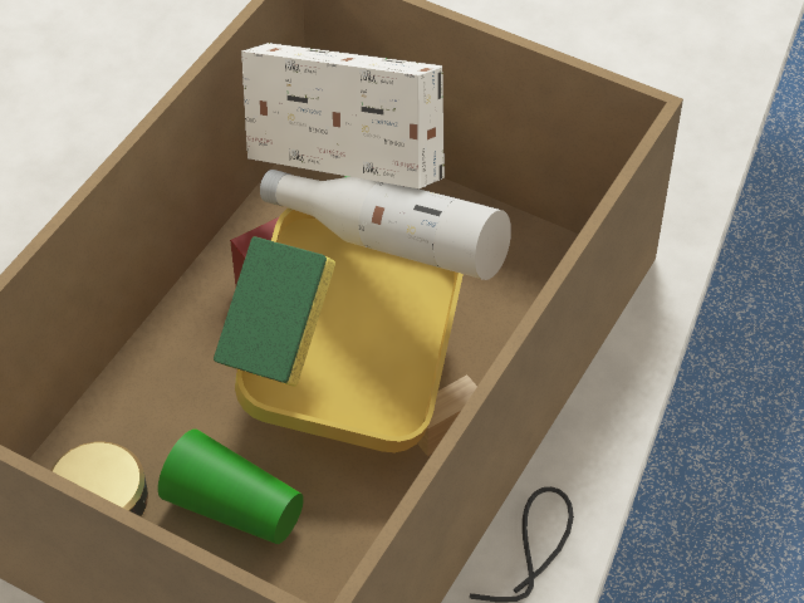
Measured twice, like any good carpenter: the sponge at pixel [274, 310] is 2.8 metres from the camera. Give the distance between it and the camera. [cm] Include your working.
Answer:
Depth ≈ 280.0 cm (your figure)
Answer: 280.0 cm
